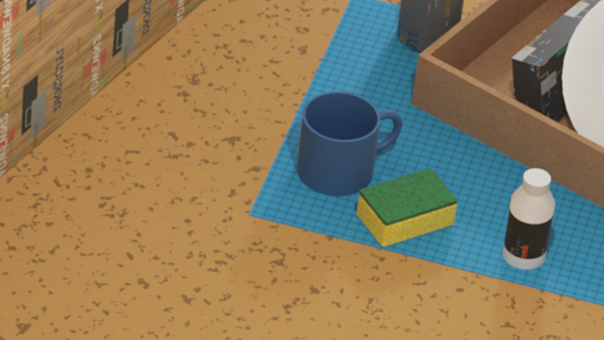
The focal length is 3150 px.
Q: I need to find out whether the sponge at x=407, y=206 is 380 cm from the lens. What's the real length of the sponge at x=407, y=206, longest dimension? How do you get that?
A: Distance ≈ 352.8 cm
Edge pixels: (362, 221), (451, 193)
Apparent span = √((451 - 362)² + (221 - 193)²) = 93 px
True span = distance × apparent span / focal length = 352.8 × 93 / 3150 = 10.4 cm
